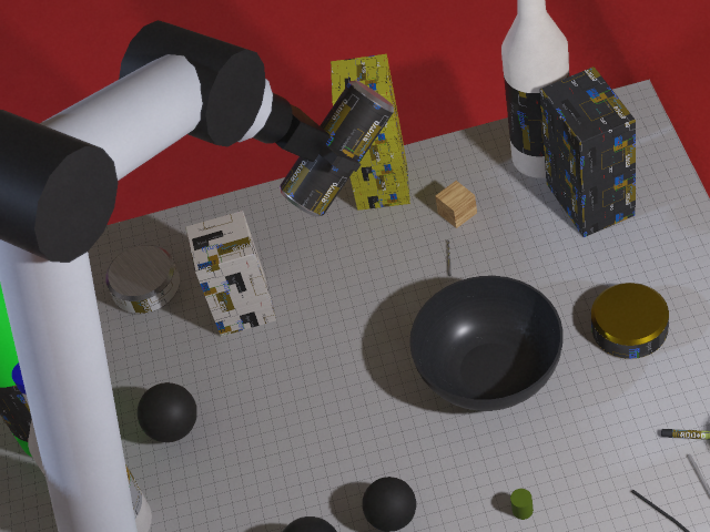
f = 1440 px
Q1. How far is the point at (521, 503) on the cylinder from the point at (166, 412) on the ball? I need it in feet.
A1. 1.3

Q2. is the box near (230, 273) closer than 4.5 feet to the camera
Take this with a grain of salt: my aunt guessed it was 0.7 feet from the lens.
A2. No.

